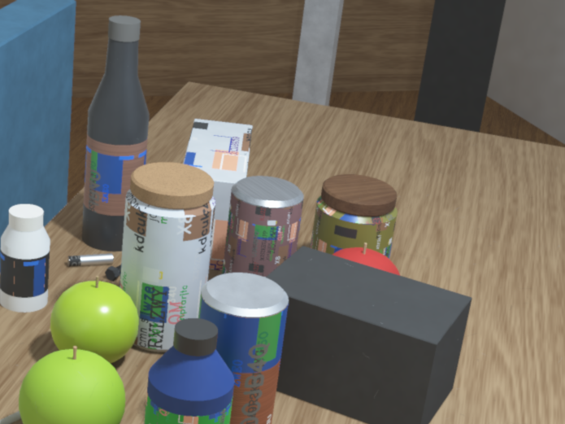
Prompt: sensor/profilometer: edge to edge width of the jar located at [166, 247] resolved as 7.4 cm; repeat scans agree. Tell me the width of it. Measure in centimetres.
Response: 7.4 cm

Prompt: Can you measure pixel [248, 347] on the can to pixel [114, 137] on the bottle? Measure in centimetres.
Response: 35.3 cm

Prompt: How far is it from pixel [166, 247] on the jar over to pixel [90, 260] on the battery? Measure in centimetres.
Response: 19.8 cm

